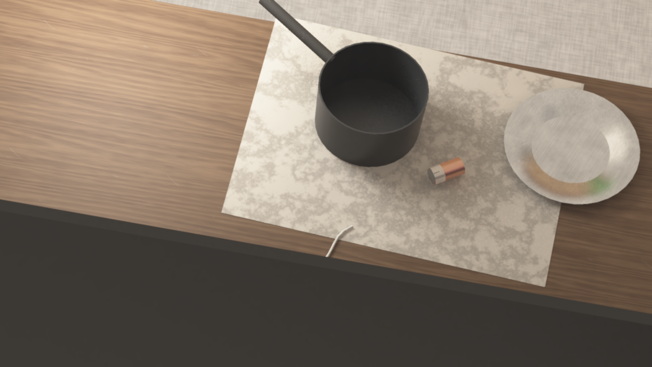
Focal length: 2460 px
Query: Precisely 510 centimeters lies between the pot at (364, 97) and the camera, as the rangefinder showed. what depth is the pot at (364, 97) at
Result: 510 centimeters
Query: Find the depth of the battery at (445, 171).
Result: about 499 centimeters
